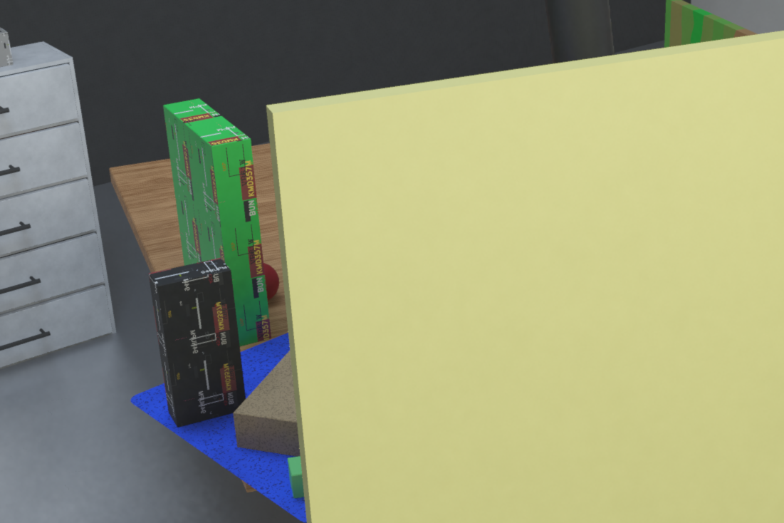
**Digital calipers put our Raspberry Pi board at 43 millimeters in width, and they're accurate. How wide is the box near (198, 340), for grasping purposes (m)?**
~0.09 meters

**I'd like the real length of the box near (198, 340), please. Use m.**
~0.19 meters

